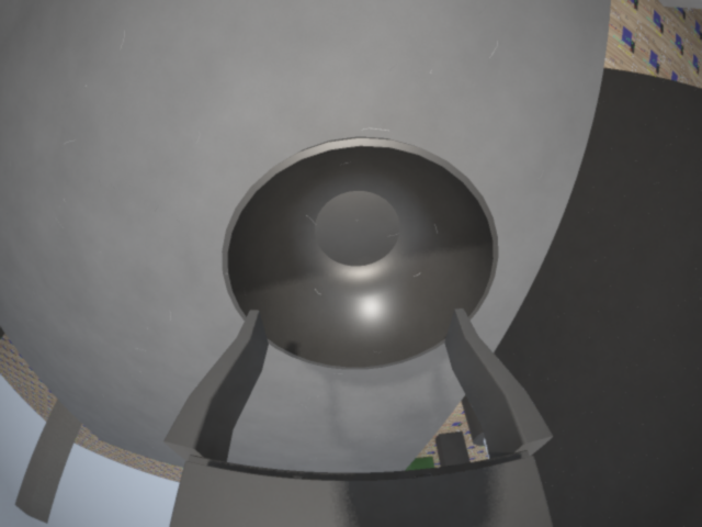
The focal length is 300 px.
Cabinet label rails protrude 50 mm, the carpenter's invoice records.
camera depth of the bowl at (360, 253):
204 mm
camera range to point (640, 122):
314 mm
